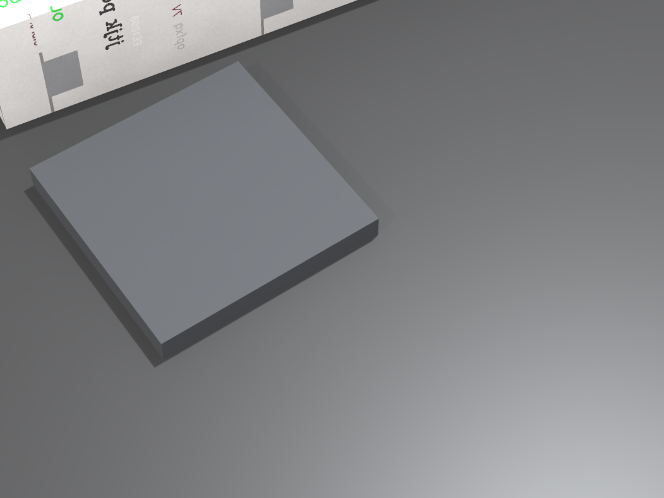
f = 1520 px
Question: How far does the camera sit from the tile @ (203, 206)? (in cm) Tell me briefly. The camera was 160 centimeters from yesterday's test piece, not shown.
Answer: The z-distance from the camera to the tile @ (203, 206) is 38.9 cm.

